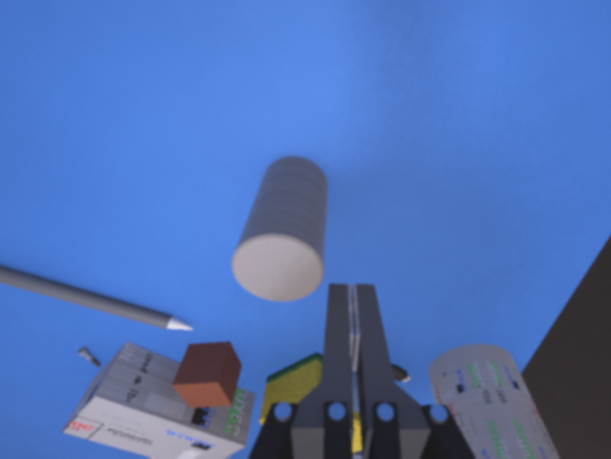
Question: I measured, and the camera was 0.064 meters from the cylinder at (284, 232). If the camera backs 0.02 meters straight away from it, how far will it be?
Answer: 0.084 meters

